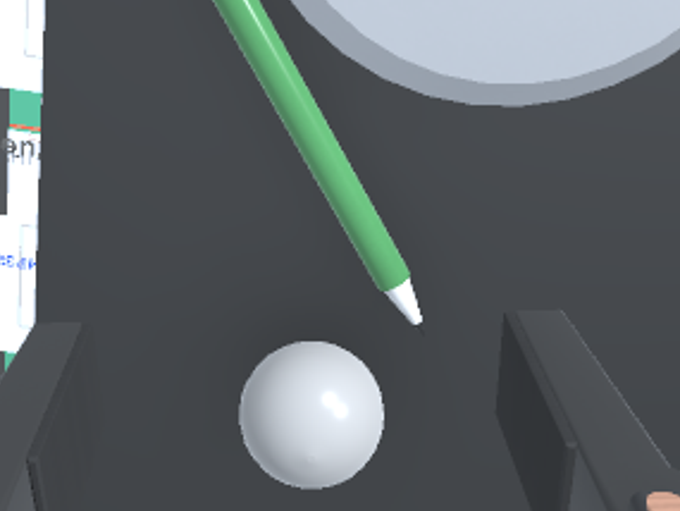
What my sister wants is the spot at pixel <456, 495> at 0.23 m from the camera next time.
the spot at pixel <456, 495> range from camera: 0.28 m
